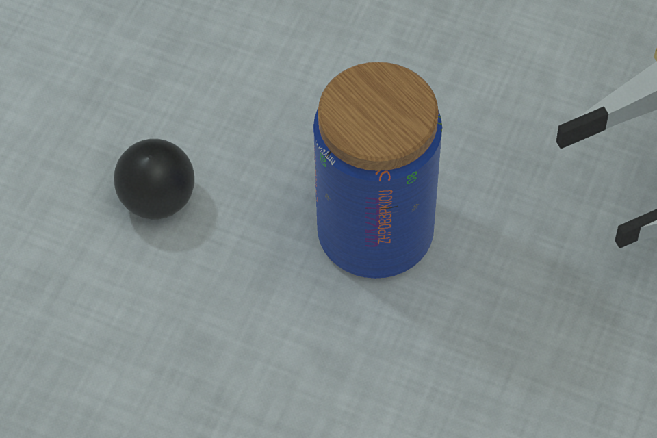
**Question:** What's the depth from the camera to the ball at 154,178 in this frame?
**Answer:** 115cm.

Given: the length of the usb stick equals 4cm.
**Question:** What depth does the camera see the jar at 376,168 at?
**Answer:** 104cm, roughly.

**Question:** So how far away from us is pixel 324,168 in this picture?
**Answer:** Depth: 107cm.

